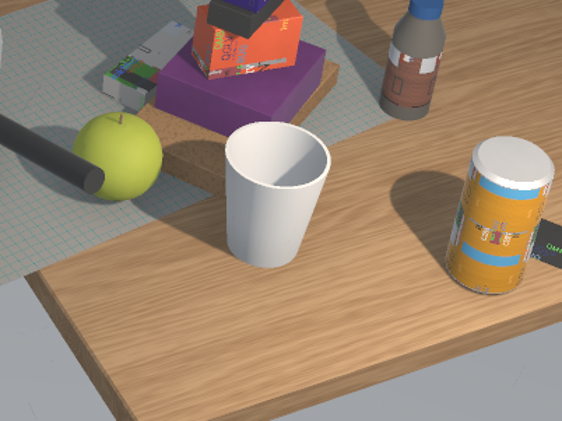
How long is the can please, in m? I'd put the can at 0.13 metres.
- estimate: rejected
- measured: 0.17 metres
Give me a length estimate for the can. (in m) It's 0.17 metres.
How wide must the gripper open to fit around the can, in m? 0.08 metres
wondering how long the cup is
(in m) 0.15 metres.
